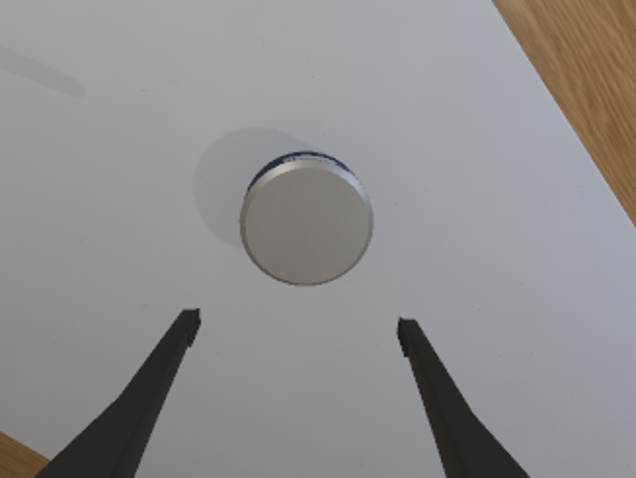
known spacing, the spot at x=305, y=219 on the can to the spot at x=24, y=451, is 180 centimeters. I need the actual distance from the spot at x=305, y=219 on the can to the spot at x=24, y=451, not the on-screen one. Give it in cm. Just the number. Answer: 180
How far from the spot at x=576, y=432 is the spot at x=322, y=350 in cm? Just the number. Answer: 29.5
